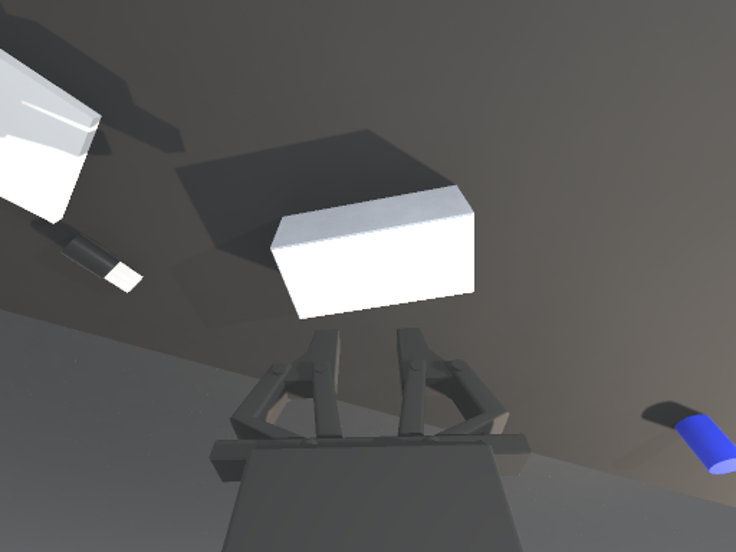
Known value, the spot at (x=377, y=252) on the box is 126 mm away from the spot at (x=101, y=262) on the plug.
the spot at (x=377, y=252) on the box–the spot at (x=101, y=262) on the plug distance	126 mm
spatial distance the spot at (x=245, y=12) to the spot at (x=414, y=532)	147 mm
